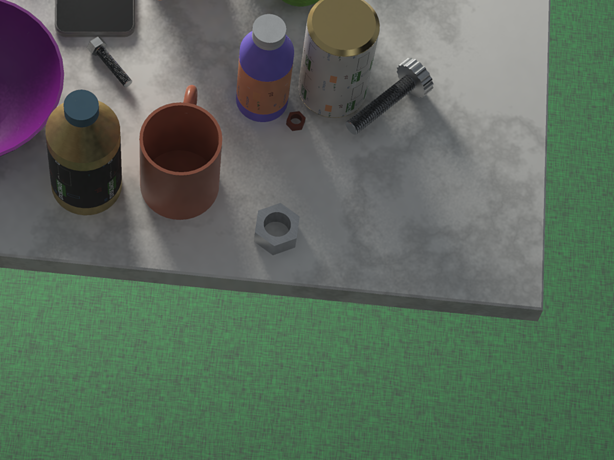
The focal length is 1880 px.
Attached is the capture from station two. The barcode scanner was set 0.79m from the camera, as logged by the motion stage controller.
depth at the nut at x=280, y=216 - 1.73m
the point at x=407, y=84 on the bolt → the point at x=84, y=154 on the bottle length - 0.33m
